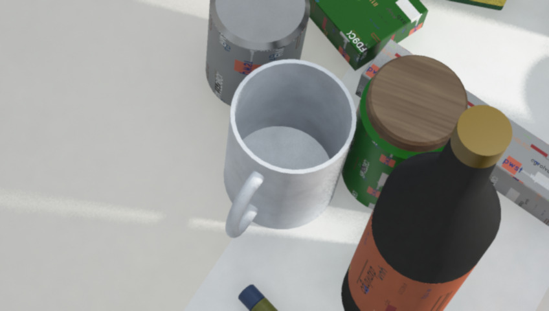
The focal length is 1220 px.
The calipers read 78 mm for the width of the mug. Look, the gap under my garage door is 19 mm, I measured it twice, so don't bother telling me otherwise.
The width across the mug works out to 78 mm.
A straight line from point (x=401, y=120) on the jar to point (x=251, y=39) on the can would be 112 mm long.
